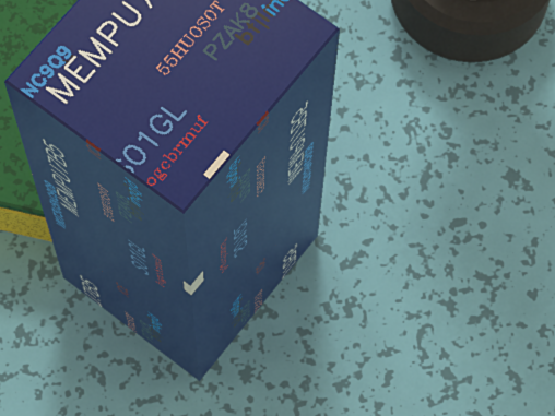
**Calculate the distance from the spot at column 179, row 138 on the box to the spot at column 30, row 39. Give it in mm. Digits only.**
207

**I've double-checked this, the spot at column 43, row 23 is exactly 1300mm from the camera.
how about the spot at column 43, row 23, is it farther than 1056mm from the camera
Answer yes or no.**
yes

